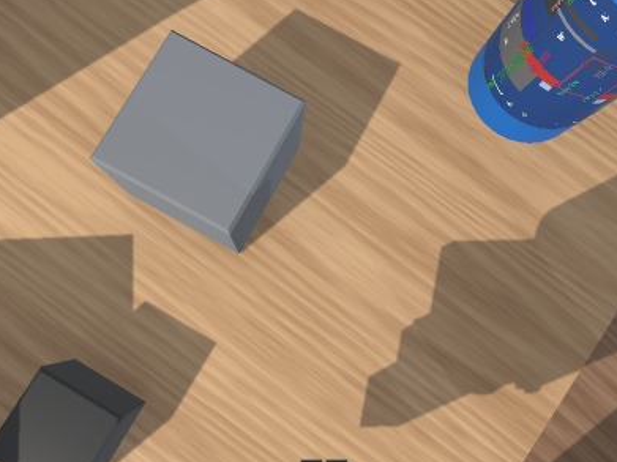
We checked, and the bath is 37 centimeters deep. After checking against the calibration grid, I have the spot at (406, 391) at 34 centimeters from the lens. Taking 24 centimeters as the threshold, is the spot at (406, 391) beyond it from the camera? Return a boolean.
True
